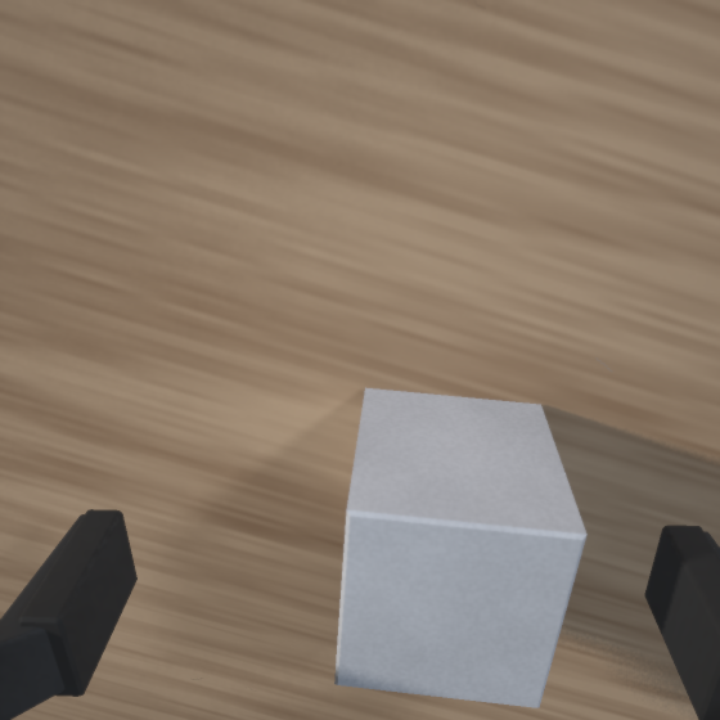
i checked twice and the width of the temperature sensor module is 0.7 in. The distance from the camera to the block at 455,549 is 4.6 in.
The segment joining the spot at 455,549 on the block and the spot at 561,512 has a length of 0.8 in.
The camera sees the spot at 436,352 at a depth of 6 in.
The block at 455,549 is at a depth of 4.6 in.
